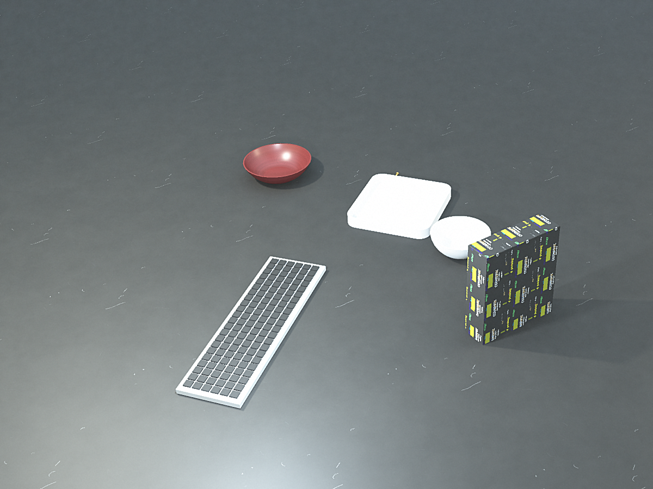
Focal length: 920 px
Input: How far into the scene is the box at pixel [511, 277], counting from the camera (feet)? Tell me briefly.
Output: 5.6 ft.
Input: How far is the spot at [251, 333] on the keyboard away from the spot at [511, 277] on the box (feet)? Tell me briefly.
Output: ~1.7 ft
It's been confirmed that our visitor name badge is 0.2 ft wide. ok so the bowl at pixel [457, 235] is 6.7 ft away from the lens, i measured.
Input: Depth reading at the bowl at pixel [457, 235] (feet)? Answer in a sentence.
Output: It's 6.7 ft, as stated.
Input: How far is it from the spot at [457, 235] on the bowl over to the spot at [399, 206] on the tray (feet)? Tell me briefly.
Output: 0.6 ft
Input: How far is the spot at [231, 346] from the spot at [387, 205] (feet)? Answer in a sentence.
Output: It comes to 2 ft.
